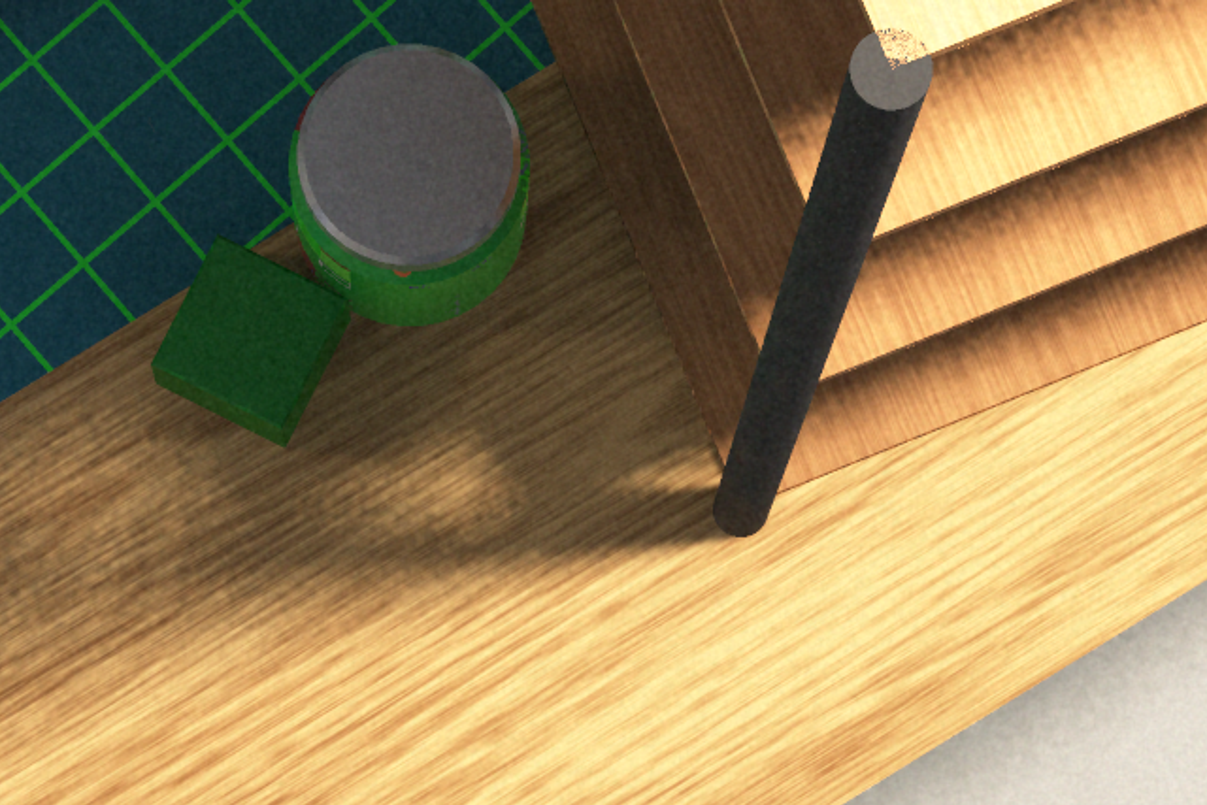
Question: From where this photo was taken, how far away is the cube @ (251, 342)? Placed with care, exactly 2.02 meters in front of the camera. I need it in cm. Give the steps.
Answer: Distance ≈ 202.0 cm, as given
No estimate is needed, so the answer is 202.0 cm.
